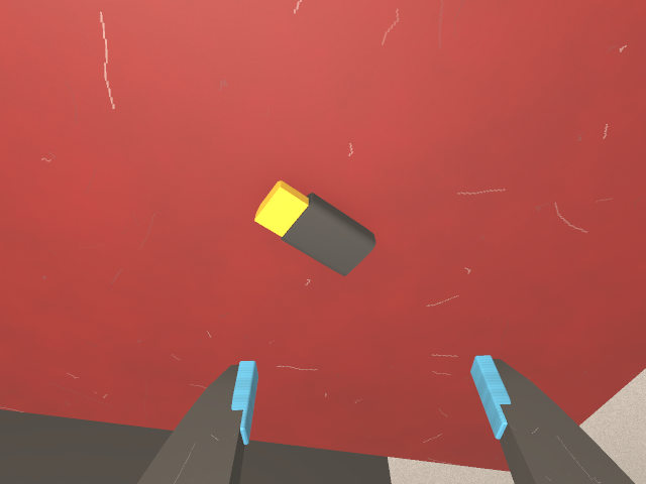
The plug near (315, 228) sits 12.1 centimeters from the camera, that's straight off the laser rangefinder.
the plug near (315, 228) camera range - 12.1 centimeters.
